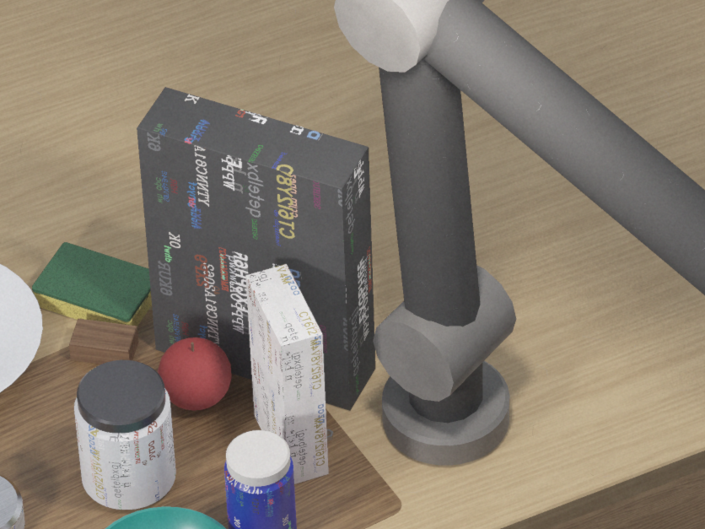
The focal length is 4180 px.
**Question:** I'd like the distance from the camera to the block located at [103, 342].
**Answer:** 12.8 ft.

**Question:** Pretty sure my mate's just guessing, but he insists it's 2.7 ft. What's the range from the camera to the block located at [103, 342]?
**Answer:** 12.8 ft.

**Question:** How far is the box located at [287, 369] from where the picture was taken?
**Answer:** 12.1 ft.

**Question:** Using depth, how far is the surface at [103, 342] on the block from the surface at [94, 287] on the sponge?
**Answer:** 0.2 ft.

